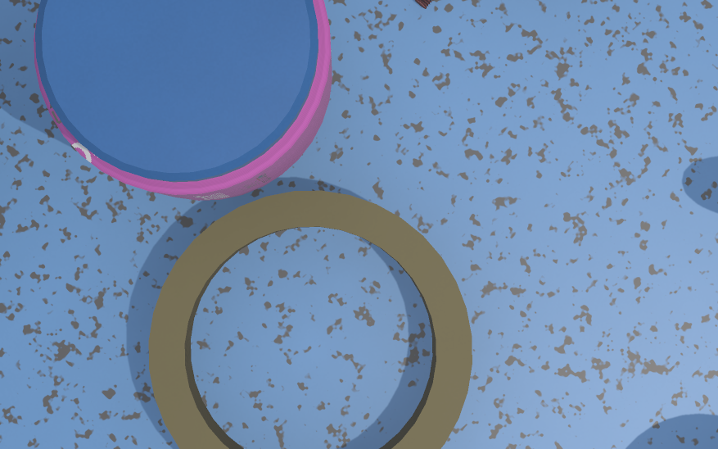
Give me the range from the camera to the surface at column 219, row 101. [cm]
50.3 centimetres

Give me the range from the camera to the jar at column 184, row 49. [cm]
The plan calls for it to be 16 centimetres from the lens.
50.3 centimetres

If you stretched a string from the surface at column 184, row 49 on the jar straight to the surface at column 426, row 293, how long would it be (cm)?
12.8 centimetres

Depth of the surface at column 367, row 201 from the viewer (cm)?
59.2 centimetres

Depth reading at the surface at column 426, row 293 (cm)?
59.2 centimetres

